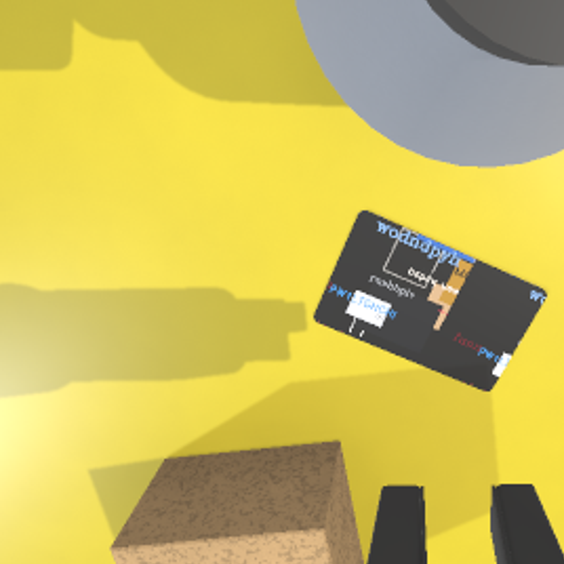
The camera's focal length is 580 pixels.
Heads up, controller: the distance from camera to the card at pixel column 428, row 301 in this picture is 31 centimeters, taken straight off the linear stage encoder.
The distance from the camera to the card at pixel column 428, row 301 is 31 centimeters.
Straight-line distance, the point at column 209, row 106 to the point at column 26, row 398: 21 centimeters.
